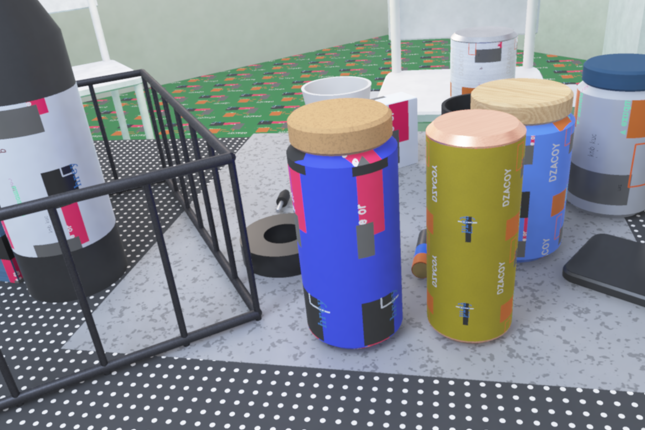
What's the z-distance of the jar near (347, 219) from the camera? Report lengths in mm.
It's roughly 311mm from the lens.
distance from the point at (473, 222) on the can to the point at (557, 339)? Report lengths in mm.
Roughly 102mm in a straight line.
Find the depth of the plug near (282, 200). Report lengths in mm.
About 542mm.
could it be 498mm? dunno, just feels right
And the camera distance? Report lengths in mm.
Roughly 542mm from the viewpoint.
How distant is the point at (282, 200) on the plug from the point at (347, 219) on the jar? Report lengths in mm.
My estimate is 237mm.
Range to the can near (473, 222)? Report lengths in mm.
I'd estimate 312mm.
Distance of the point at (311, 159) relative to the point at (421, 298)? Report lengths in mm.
Close to 149mm.
